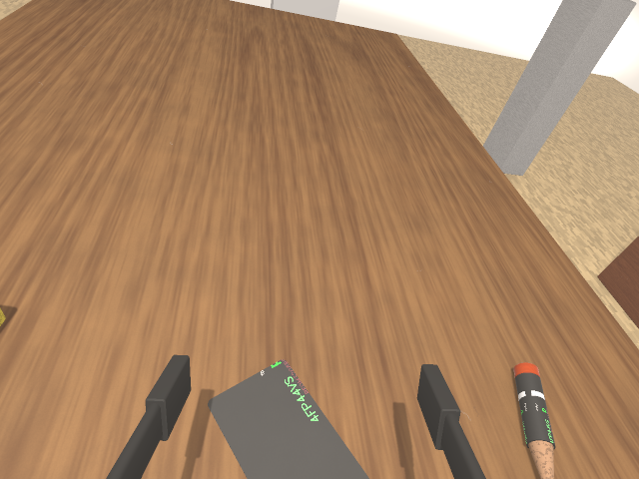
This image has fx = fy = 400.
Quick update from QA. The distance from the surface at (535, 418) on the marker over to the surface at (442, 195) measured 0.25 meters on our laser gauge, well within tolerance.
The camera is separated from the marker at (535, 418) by 0.242 meters.
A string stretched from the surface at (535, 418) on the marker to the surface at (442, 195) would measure 0.25 meters.
